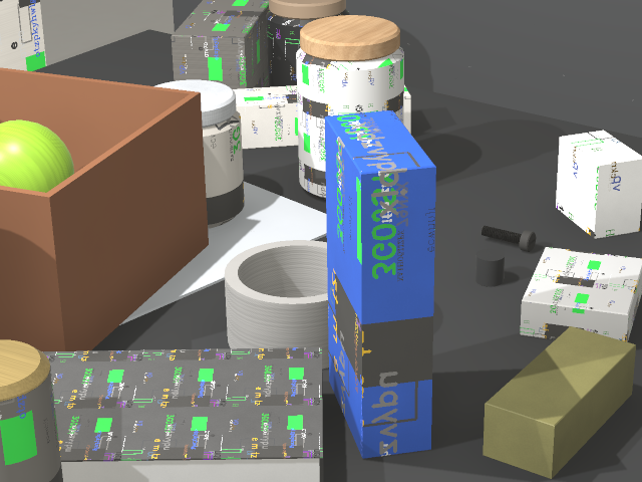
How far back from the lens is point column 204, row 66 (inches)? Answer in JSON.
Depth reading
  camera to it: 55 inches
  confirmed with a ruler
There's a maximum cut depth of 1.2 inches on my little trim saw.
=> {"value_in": 55}
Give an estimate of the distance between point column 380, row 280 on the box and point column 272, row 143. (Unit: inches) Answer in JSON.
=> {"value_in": 21.1}
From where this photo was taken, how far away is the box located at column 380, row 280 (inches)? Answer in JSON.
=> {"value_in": 32.7}
